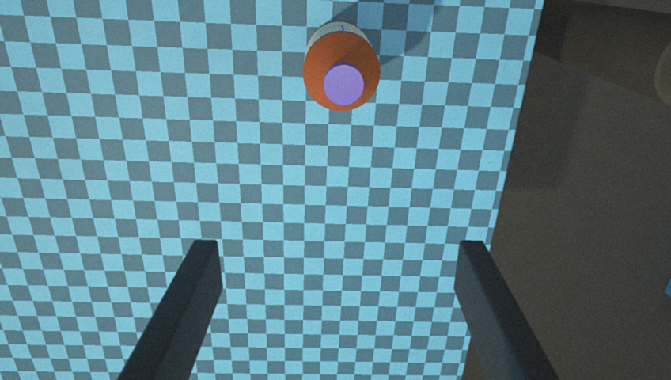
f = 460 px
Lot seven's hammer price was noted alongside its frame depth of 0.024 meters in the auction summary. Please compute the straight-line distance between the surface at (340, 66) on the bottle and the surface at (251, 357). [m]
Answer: around 0.466 meters
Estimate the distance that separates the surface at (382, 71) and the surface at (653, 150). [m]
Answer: around 1.288 meters
